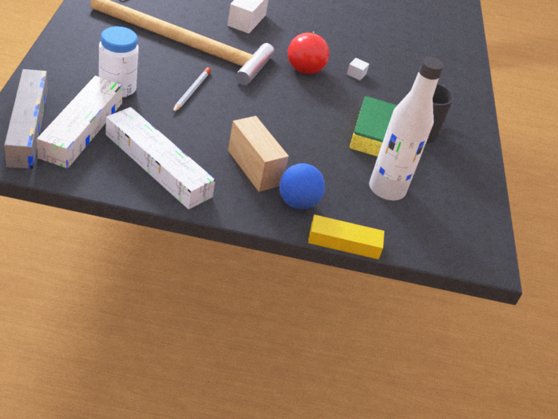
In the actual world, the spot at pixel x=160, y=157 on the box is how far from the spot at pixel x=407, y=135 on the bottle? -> 357 millimetres
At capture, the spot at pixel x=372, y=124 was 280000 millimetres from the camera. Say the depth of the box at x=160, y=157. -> 1120 millimetres
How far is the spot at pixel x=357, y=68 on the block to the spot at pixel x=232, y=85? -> 237 millimetres
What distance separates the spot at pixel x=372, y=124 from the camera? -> About 1269 millimetres, going by the photo. Is 280000 millimetres a typo?
